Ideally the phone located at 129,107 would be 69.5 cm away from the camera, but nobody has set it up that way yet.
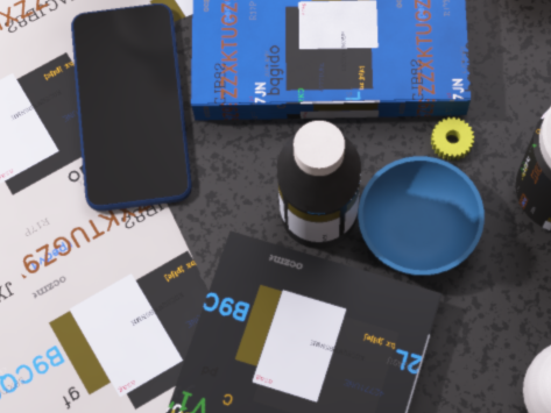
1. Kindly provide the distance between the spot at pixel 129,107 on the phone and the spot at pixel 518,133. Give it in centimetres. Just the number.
27.1
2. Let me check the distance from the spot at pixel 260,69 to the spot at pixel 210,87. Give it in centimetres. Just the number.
3.7
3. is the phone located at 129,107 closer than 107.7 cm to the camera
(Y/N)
Y
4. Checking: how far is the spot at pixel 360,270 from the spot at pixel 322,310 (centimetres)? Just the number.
3.7
